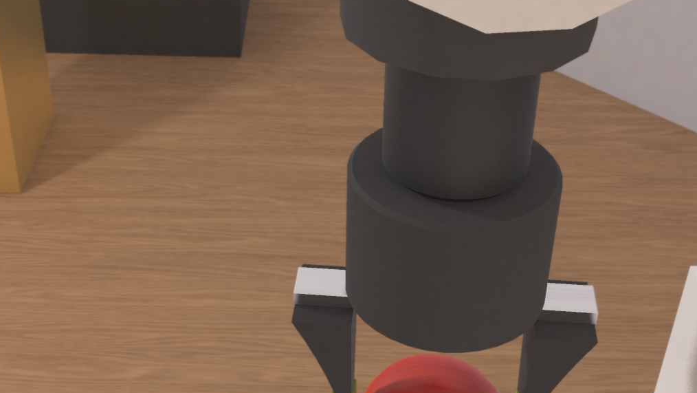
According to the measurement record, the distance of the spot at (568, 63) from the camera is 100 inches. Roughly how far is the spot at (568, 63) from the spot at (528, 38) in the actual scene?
94 inches.
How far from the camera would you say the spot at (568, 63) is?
100 inches.
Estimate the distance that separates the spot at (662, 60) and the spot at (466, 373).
84.8 inches.
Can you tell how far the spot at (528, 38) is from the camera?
8.8 inches.
